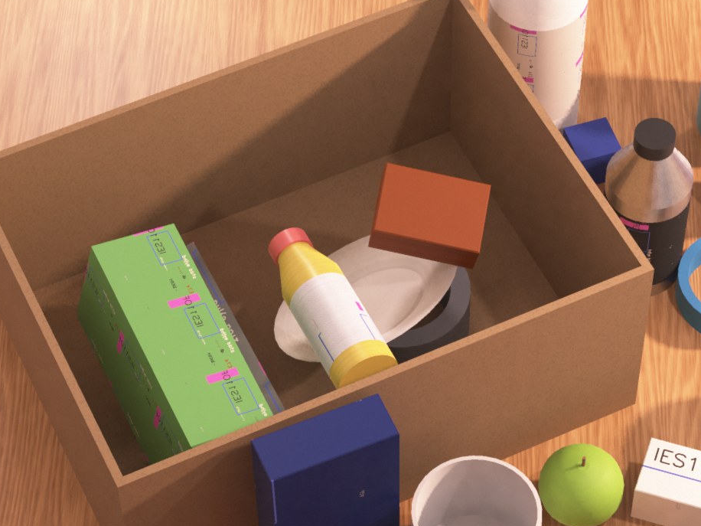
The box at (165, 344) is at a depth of 5.4 ft.
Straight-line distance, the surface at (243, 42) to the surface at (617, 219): 1.5 ft.
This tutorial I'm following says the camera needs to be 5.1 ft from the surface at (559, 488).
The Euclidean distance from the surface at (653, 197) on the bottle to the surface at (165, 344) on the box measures 1.3 ft.
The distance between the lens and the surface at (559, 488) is 5.6 ft.
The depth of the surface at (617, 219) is 5.6 ft.
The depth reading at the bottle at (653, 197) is 5.8 ft.
